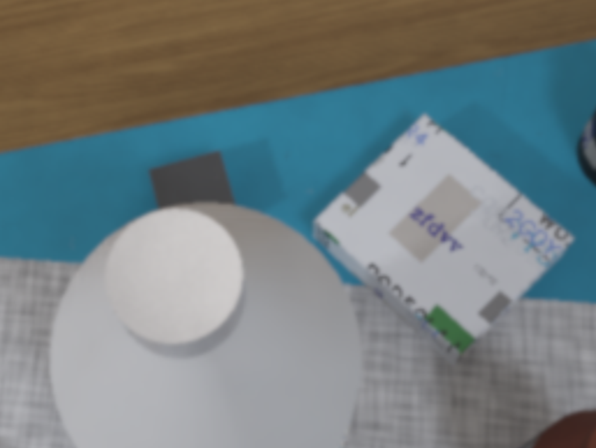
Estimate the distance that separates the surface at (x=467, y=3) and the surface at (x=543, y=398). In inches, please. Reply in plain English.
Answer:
Taking depth into account, the surface at (x=467, y=3) and the surface at (x=543, y=398) are 40.5 in apart.
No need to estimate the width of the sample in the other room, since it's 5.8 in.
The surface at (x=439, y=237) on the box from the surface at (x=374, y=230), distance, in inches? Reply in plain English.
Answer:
Going straight from the surface at (x=439, y=237) on the box to the surface at (x=374, y=230) covers 1.2 in.
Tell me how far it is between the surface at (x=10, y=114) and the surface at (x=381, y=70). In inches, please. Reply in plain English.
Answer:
The direct distance between the surface at (x=10, y=114) and the surface at (x=381, y=70) works out to 19.5 in.
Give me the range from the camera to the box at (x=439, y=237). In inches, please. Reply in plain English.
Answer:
The z-distance from the camera to the box at (x=439, y=237) is 21.4 in.
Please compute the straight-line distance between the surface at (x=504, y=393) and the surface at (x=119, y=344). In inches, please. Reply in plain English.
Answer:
The direct distance between the surface at (x=504, y=393) and the surface at (x=119, y=344) works out to 12.4 in.
